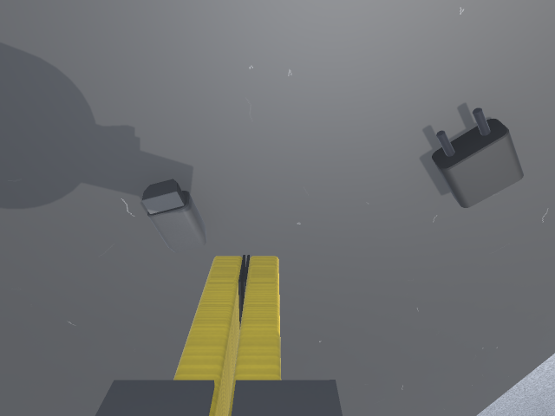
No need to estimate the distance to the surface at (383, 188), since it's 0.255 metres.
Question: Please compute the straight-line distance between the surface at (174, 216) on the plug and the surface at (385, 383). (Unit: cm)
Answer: I get 39.2 cm.

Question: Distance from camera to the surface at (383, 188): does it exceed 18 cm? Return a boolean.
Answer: true

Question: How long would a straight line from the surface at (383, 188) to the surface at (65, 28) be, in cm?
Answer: It comes to 19.8 cm.

